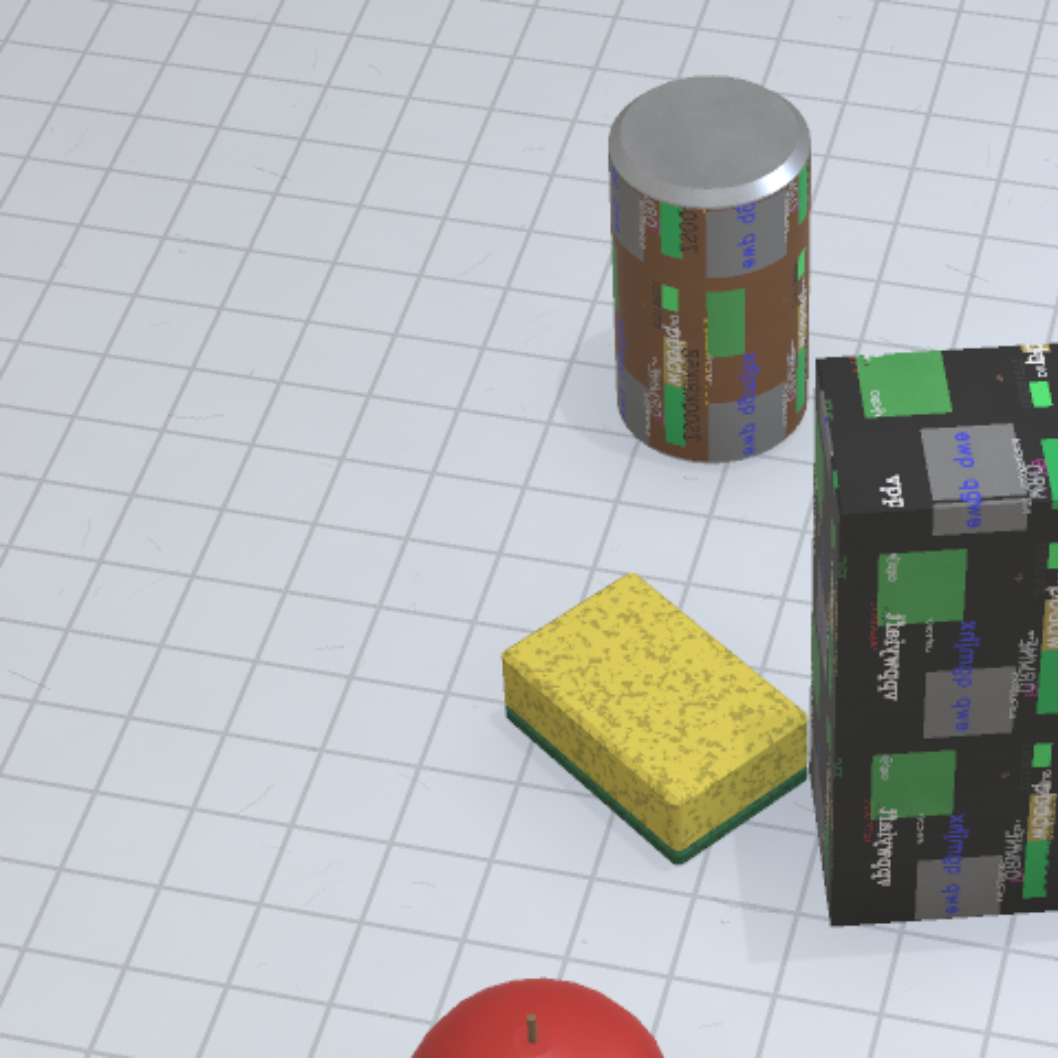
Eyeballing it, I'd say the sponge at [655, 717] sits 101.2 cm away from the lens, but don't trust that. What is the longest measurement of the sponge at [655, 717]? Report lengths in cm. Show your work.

Distance from the camera: about 121.0 cm
Edges: (549, 621), (761, 807)
Apparent size = sqrt((761 - 549)^2 + (807 - 621)^2) = 282 px
Focal length: about 3860 px
Actual size = distance from the camera * apparent size / focal length = 121.0 * 282 / 3860 = 8.8 cm
